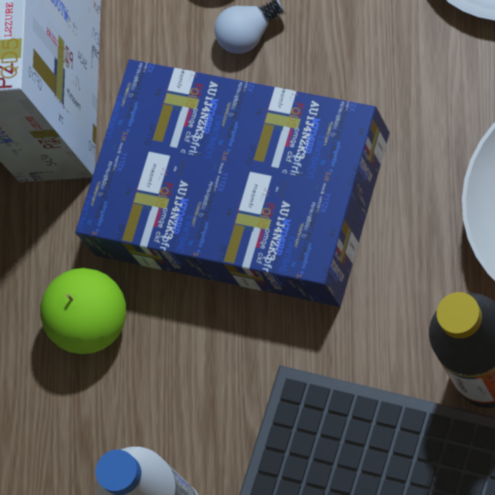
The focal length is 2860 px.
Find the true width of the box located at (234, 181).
~0.21m
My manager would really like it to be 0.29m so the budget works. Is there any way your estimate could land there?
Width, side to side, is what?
~0.21m
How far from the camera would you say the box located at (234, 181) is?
~2.15m
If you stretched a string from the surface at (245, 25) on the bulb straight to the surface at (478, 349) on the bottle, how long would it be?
~0.37m
